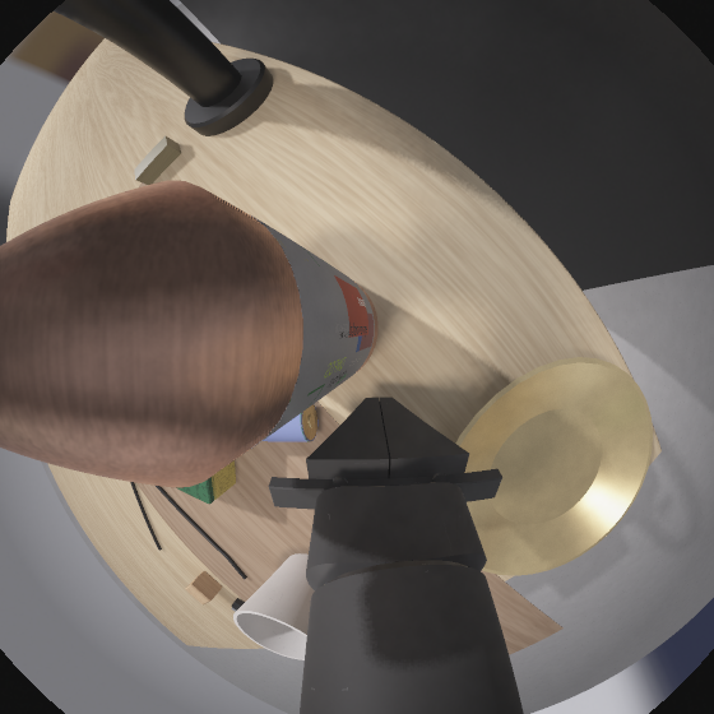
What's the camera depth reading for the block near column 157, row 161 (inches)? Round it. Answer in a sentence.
It's about 7 inches away.

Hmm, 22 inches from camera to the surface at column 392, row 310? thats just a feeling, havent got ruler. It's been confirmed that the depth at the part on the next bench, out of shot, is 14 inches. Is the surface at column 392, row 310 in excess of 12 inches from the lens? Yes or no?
No

